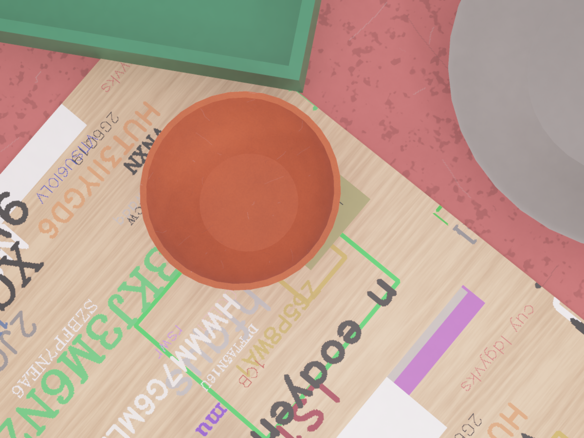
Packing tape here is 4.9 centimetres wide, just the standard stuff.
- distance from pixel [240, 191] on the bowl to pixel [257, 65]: 6.1 centimetres
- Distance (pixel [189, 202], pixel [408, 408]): 14.3 centimetres
